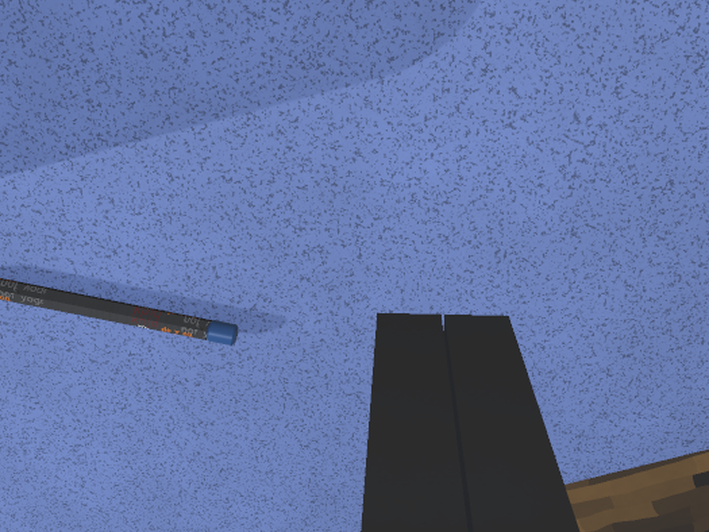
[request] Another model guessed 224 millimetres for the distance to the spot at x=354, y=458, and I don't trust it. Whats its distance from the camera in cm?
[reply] 31 cm.
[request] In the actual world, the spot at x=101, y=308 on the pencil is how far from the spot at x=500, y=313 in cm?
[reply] 16.2 cm.
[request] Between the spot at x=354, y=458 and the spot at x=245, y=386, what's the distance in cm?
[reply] 6.6 cm.
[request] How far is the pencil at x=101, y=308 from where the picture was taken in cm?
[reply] 26.5 cm.
